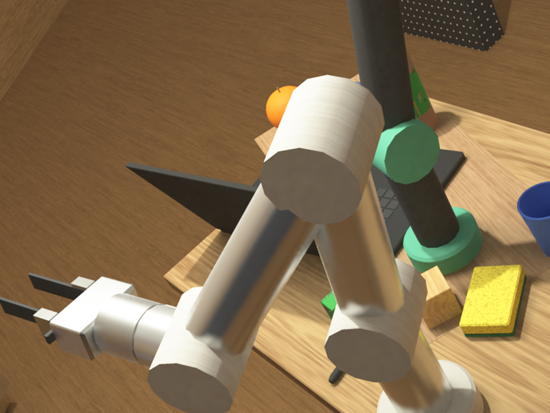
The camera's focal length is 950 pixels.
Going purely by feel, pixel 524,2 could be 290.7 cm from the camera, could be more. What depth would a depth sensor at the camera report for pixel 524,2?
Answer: 327.9 cm
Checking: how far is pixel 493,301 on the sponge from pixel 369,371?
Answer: 24.8 cm
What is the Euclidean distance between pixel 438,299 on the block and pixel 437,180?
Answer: 15.4 cm
